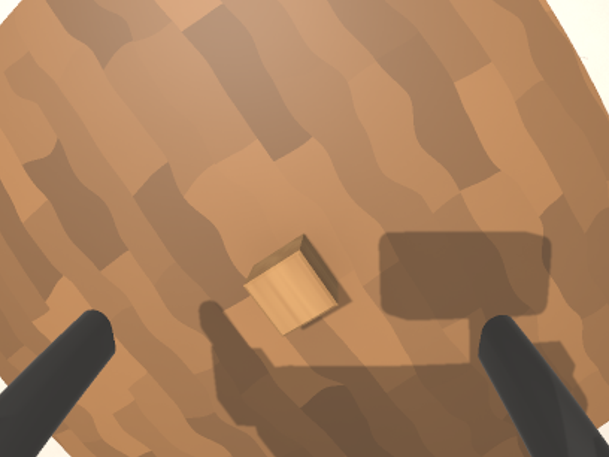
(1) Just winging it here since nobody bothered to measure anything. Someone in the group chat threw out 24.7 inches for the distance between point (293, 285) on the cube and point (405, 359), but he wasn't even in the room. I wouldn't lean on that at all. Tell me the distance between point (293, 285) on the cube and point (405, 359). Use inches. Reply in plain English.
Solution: Around 2.7 inches, point to point.
